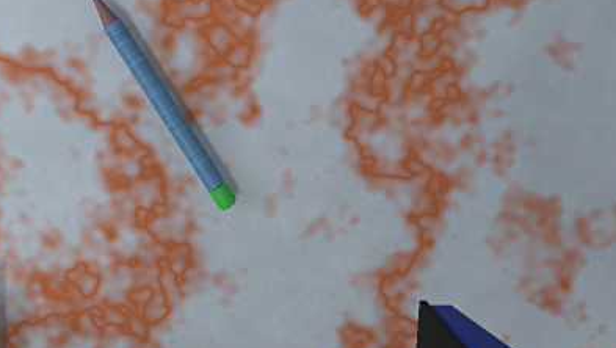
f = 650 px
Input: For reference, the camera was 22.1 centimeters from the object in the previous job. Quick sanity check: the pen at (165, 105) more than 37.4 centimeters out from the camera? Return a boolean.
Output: false
